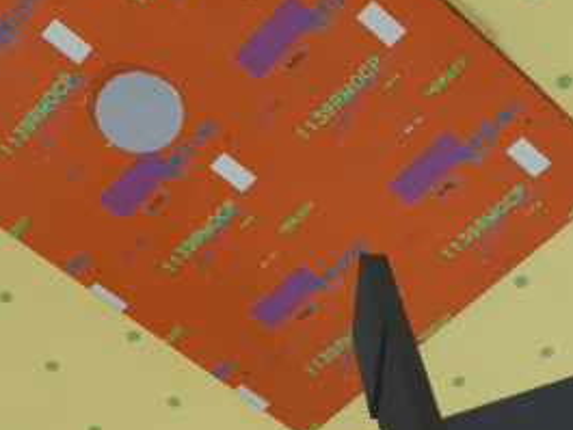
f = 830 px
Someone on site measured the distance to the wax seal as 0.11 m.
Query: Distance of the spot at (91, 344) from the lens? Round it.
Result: Roughly 0.32 m.
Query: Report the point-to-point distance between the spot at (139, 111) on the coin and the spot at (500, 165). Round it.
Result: Roughly 0.11 m.
